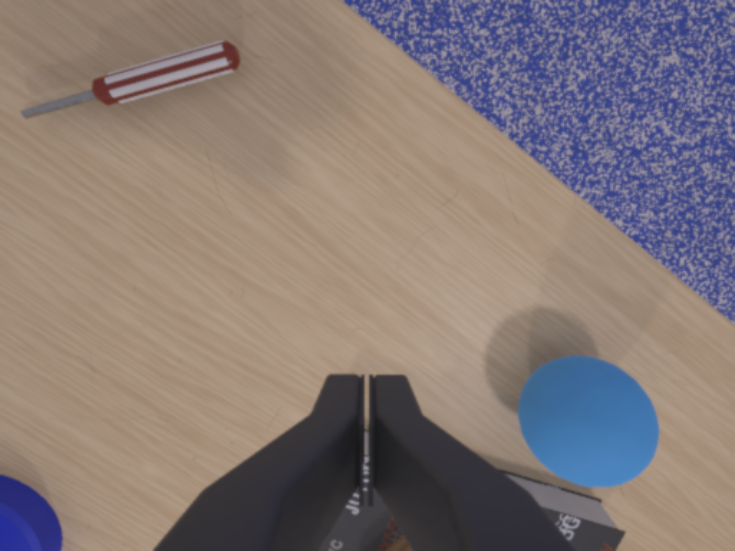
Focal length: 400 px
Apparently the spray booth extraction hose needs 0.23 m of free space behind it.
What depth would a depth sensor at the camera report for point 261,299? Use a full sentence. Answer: The camera sees point 261,299 at a depth of 0.241 m.
